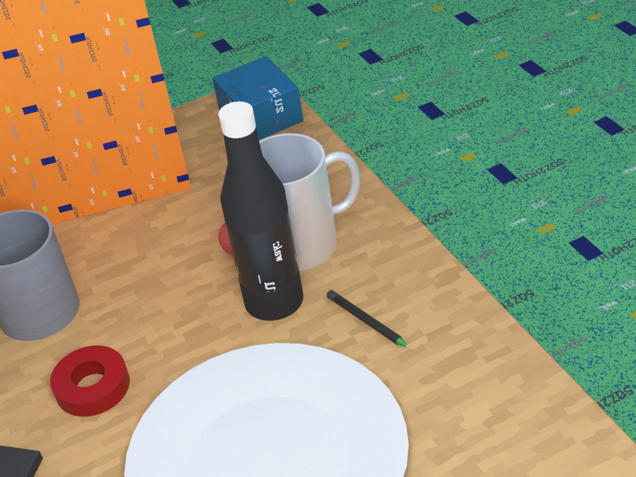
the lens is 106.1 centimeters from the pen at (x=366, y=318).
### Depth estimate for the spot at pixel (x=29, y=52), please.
Approx. 109.4 centimeters.

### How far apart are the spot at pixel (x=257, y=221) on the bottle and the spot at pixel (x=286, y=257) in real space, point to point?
Approx. 6.2 centimeters.

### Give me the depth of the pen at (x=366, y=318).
106.1 centimeters.

